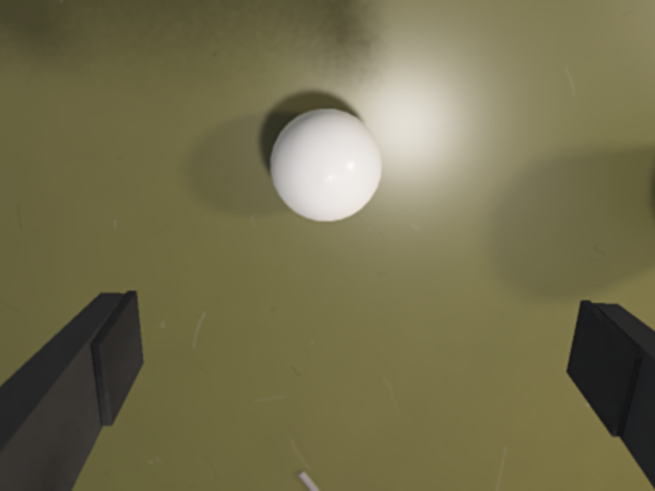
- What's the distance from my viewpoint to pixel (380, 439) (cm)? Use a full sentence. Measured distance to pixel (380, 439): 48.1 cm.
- In camera coordinates, pixel (380, 439) has a depth of 48.1 cm.
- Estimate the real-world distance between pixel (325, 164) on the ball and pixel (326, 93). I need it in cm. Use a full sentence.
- Going straight from pixel (325, 164) on the ball to pixel (326, 93) covers 7.4 cm.
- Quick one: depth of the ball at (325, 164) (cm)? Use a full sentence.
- The distance from the camera to the ball at (325, 164) is 33.1 cm.
